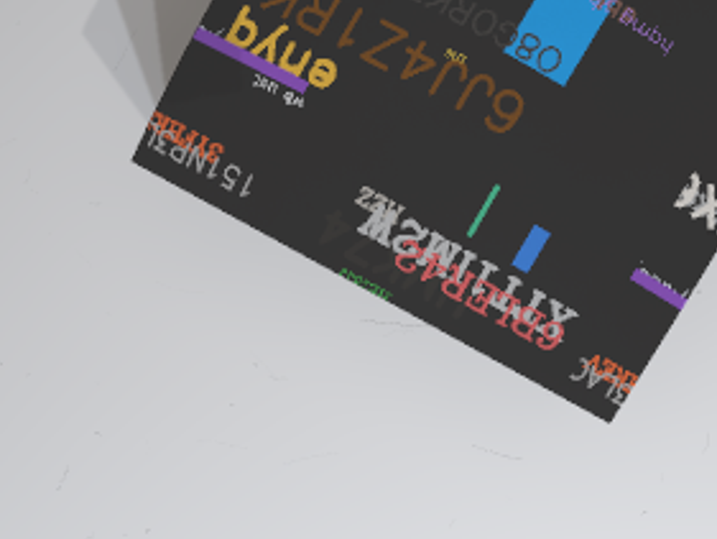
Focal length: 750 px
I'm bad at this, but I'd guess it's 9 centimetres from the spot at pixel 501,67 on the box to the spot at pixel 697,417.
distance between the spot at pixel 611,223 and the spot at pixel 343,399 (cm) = 9
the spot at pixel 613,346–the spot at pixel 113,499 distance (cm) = 16
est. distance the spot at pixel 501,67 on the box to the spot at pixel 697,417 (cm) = 11
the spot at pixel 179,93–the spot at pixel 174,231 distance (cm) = 5
